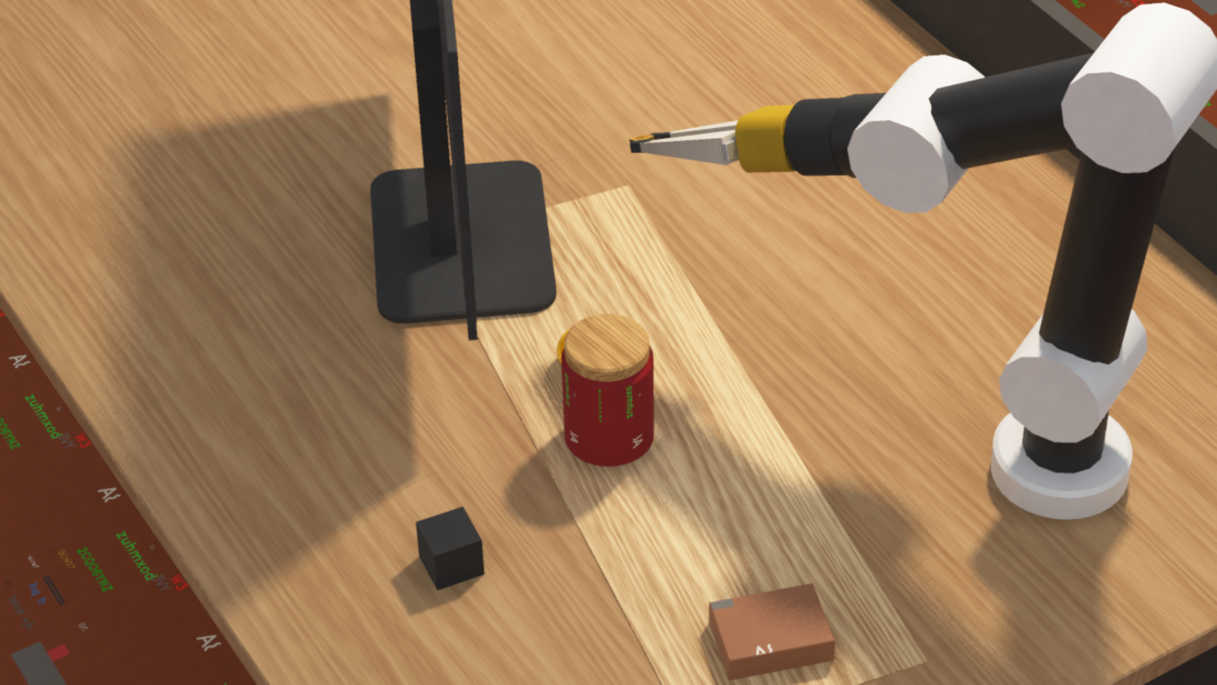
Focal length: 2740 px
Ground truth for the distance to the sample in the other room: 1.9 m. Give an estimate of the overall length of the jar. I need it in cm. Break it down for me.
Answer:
Distance ≈ 241.0 cm
Edges: (606, 314), (608, 466)
Apparent span = √((608 - 606)² + (466 - 314)²) = 152 px
True span = distance × apparent span / focal length = 241.0 × 152 / 2740 = 13.4 cm
